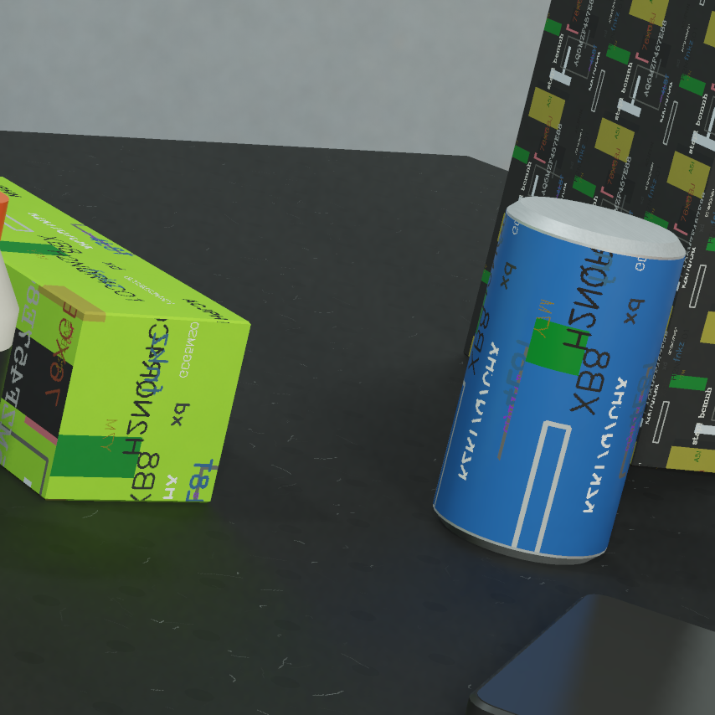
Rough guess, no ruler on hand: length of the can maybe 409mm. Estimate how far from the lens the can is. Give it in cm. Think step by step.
Real size ≈ 13.2 cm
Edges: (509, 556), (602, 207)
Apparent size = √((602 - 509)² + (556 - 207)²) = 361 px
Focal length ≈ 2690 px
Distance = focal length · real size / apparent size = 2690 · 13.2 / 361 = 98.4 cm
